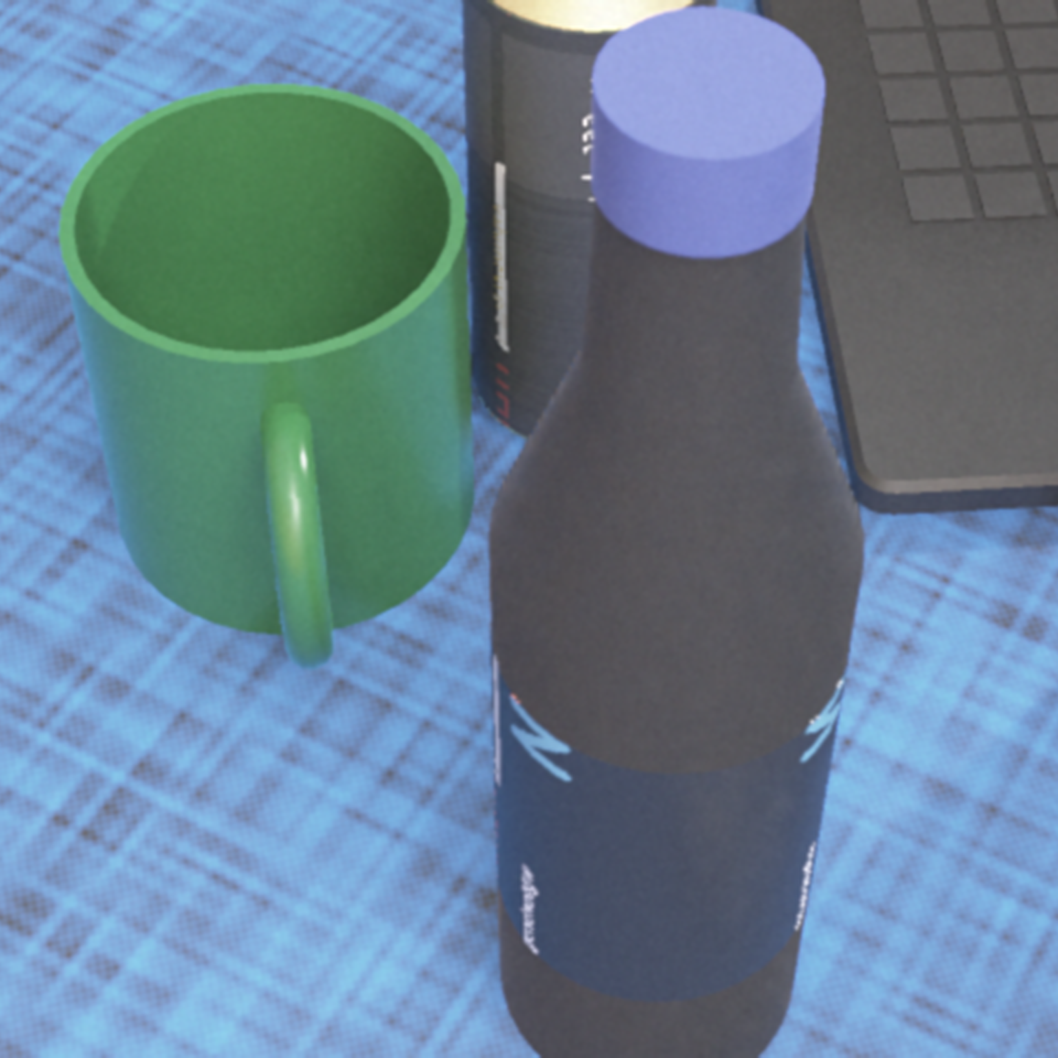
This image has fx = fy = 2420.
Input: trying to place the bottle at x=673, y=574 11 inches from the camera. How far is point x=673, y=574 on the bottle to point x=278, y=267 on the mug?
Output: 9.3 inches
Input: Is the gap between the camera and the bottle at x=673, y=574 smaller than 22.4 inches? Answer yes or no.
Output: Yes
